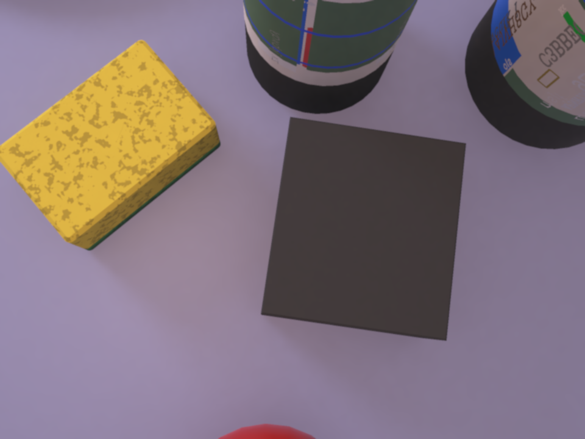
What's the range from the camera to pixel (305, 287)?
26.9 centimeters
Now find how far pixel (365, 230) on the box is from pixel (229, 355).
9.4 centimeters
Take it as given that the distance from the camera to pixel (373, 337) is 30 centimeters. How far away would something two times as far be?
60 centimeters
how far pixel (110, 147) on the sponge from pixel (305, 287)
10.6 centimeters
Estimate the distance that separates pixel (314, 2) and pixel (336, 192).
8.6 centimeters
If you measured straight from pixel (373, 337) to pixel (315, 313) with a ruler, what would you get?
5.4 centimeters
